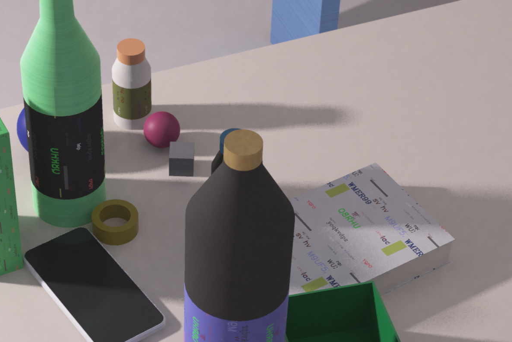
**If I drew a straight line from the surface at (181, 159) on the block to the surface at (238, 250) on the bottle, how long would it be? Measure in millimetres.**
398 mm or so.

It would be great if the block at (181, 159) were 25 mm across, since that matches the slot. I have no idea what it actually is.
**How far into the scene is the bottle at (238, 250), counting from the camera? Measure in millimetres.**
1091 mm.

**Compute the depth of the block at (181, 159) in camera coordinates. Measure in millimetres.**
Around 1479 mm.

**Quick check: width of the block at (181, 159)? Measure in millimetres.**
That'd be about 26 mm.

